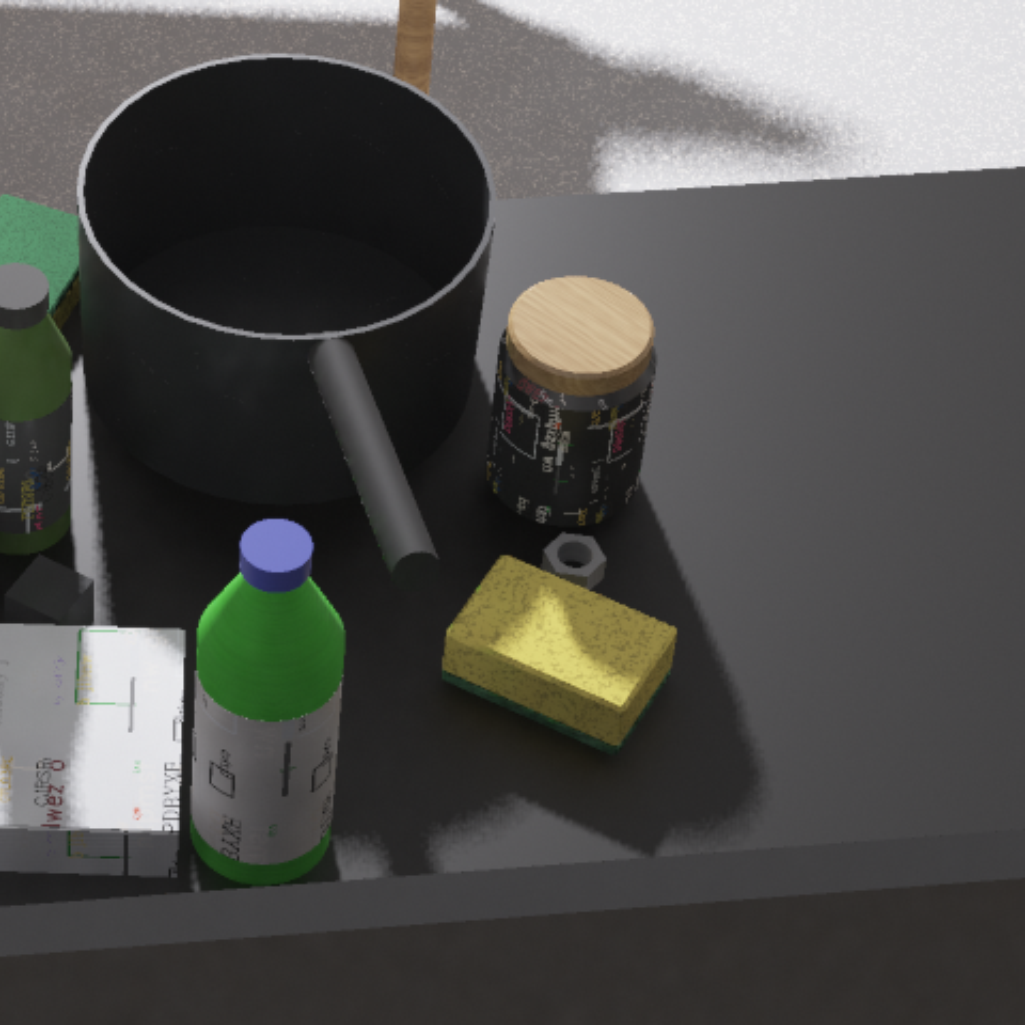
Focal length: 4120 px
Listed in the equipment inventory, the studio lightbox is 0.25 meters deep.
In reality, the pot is 0.19 meters wide.
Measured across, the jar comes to 0.07 meters.
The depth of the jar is 1.91 meters.
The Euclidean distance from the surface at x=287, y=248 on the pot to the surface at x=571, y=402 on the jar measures 0.24 meters.
